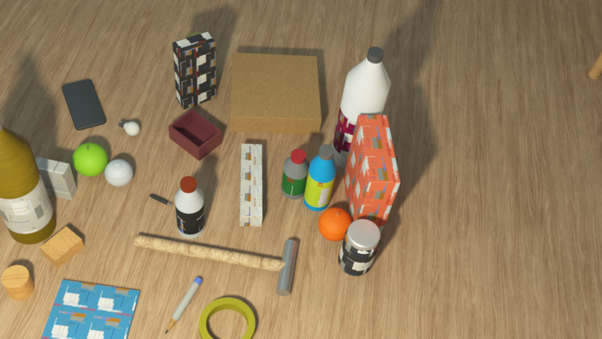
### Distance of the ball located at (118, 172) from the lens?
134 centimeters.

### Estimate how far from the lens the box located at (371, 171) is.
122 centimeters.

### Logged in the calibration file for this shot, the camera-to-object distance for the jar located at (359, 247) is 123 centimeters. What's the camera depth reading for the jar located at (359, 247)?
123 centimeters.

